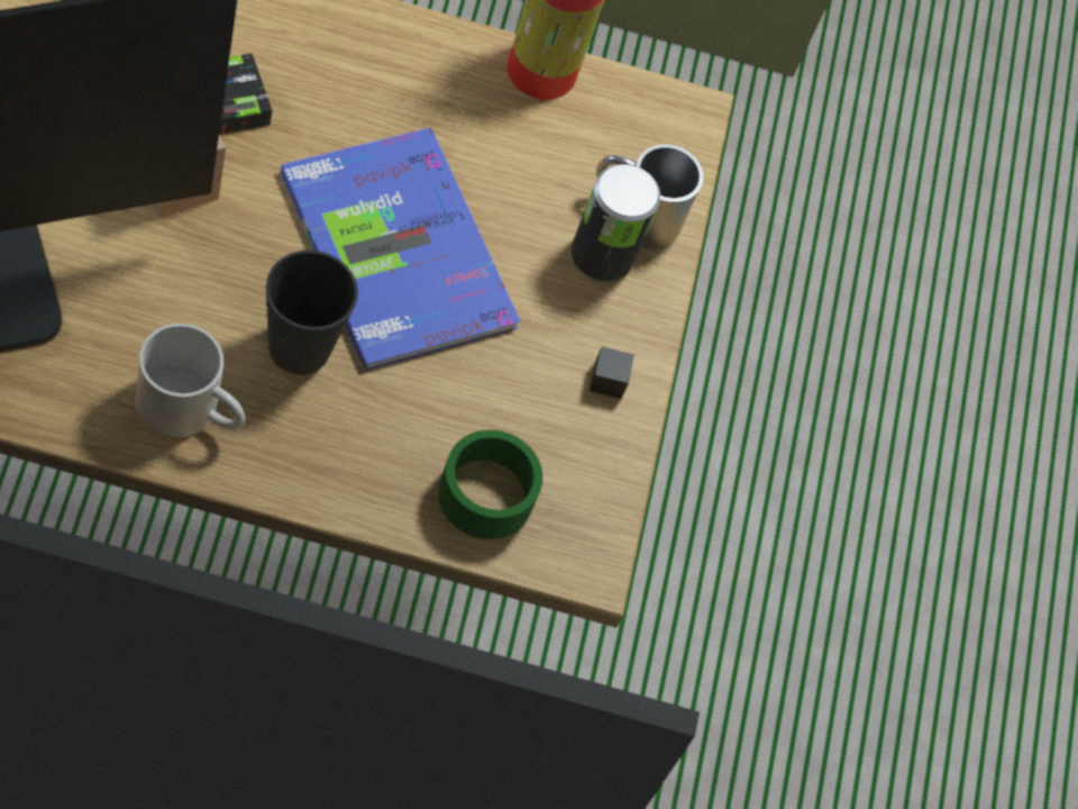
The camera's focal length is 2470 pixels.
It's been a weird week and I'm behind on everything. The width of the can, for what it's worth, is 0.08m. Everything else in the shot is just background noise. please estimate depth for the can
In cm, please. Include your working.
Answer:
Real span = 8.0 cm (given)
Opposite edges: (584, 211), (645, 235)
Apparent span = sqrt((645 - 584)^2 + (235 - 211)^2) = 66 px
Depth = focal length * real span / apparent span = 2470 * 8.0 / 66 = 299.4 cm
